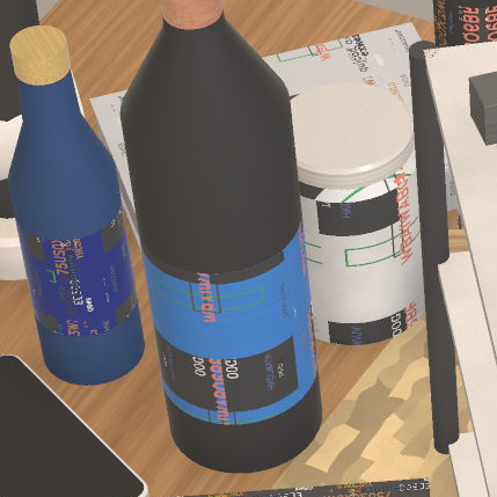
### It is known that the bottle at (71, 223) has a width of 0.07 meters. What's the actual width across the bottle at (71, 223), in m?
0.07 meters wide.

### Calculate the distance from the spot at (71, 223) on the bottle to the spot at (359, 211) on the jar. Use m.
I get 0.19 meters.

